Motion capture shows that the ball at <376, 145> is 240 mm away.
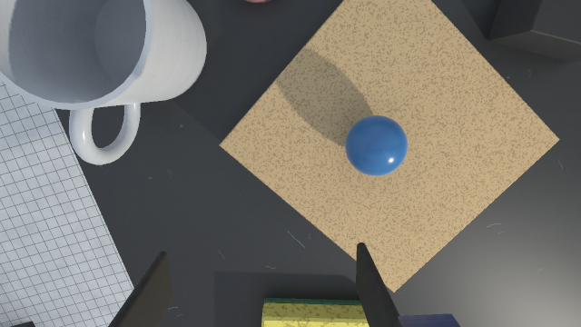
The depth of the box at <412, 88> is 278 mm.
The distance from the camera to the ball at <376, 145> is 240 mm.
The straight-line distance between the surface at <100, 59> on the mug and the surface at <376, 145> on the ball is 253 mm.
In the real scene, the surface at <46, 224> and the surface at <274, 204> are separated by 1434 mm, point to point.
